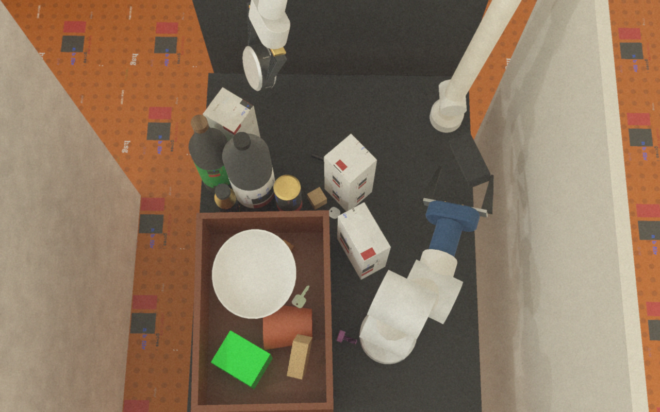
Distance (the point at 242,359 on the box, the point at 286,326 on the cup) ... 0.1 m
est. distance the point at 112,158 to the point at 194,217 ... 0.4 m
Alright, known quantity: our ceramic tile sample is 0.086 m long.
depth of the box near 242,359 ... 1.6 m
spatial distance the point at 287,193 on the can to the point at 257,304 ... 0.2 m
